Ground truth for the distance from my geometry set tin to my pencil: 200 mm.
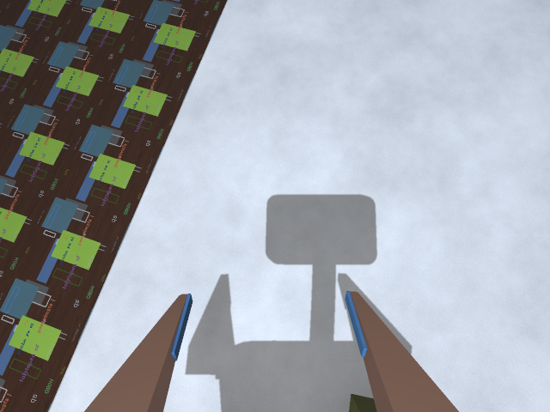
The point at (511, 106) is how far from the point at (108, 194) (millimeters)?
1096
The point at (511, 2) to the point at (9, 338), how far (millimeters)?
1398
